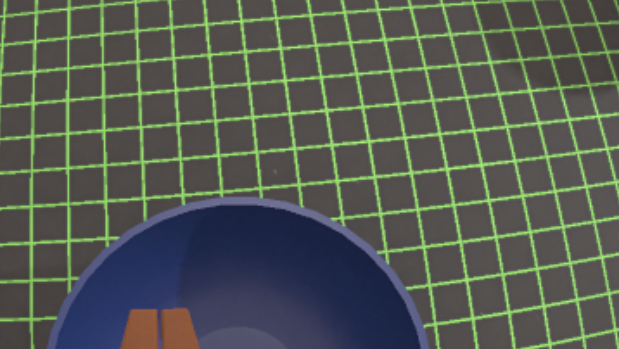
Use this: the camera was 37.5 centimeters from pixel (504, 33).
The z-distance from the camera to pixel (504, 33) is 37.5 centimeters.
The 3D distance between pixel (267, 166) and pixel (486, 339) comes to 12.9 centimeters.
